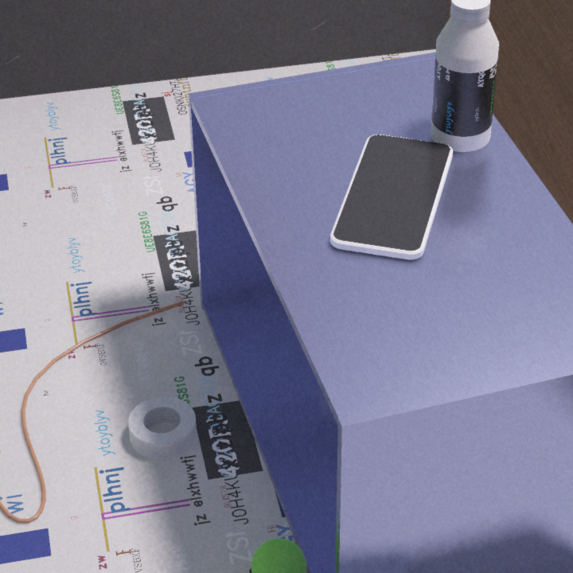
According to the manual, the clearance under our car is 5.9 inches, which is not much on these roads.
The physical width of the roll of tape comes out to 2.2 inches.
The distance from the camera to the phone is 47 inches.
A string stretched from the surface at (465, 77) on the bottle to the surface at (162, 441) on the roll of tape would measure 15.6 inches.
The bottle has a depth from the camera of 47.6 inches.
